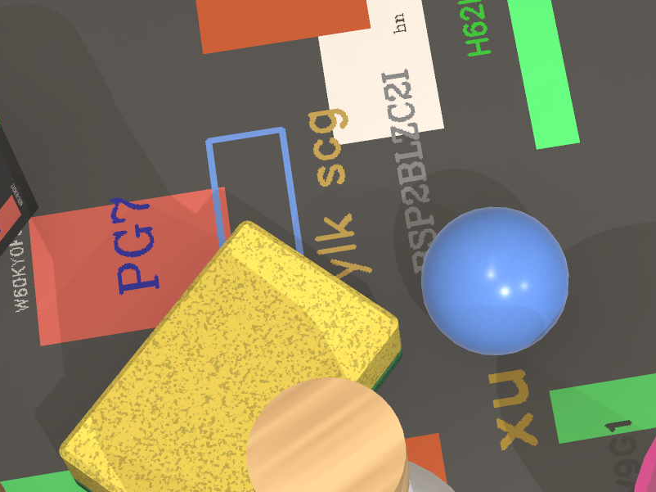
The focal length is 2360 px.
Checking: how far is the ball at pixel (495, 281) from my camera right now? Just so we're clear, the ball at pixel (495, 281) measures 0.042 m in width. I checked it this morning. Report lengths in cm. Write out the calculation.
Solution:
Real size ~ 4.2 cm (as stated)
Edges: (421, 281), (568, 281)
Apparent size = 568 - 421 = 147 px
Depth = focal length * real size / apparent size = 2360 * 4.2 / 147 = 67.4 cm
